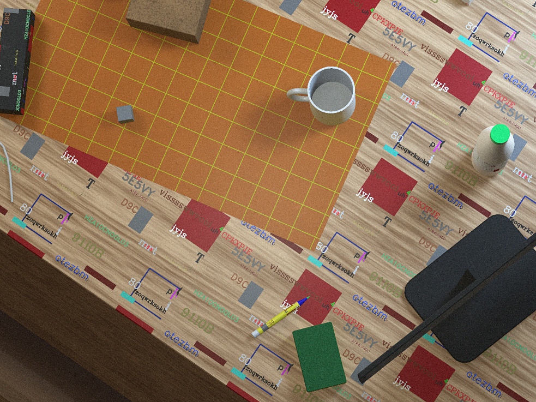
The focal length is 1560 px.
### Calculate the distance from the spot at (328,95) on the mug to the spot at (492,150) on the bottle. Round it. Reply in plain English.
The distance is about 1ft.

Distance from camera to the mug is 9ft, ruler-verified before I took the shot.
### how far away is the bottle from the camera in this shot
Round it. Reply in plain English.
Depth: 8ft.

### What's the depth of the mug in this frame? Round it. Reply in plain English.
That's given as 9ft.

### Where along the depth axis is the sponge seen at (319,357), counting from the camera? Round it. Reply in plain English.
The camera is 9ft from the sponge seen at (319,357).

